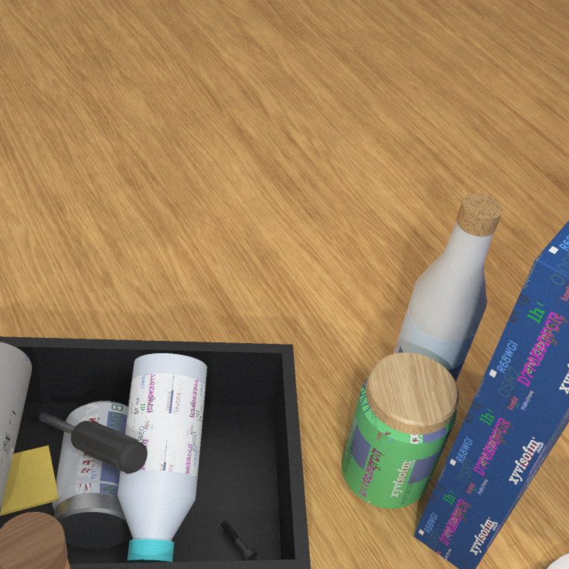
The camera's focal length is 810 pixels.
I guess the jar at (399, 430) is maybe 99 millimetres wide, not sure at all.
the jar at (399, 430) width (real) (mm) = 71
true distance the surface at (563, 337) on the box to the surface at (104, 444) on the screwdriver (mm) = 309
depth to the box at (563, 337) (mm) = 457
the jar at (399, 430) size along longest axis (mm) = 131
